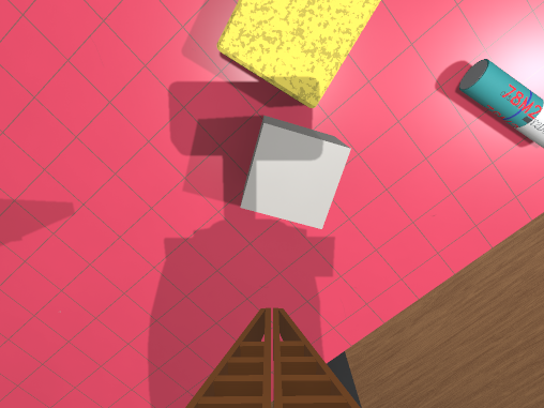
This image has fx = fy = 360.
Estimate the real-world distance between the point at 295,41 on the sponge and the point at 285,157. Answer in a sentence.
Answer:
It comes to 6.1 centimeters.
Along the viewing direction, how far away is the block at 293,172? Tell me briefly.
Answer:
19.1 centimeters.
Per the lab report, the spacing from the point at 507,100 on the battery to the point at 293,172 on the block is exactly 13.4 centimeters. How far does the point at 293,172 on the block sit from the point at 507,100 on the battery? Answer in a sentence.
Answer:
I get 13.4 centimeters.
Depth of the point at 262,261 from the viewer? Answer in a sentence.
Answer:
That's 26.1 centimeters.
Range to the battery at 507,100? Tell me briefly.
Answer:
20.8 centimeters from the camera.
